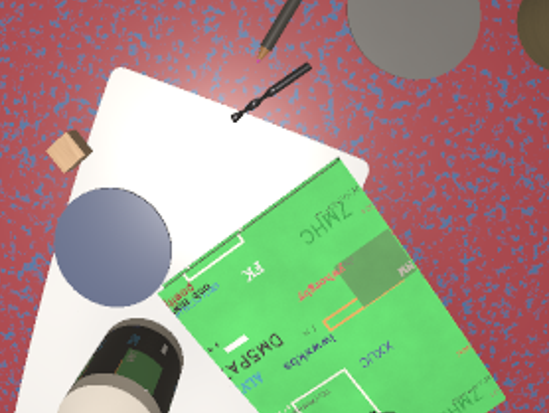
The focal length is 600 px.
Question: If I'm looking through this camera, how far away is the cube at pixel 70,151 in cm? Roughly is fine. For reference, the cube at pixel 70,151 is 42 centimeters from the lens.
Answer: 42 centimeters

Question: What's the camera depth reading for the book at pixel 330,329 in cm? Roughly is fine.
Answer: 45 centimeters

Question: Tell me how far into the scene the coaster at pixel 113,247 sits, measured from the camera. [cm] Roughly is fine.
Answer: 45 centimeters

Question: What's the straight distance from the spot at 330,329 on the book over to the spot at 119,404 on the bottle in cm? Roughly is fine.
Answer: 17 centimeters

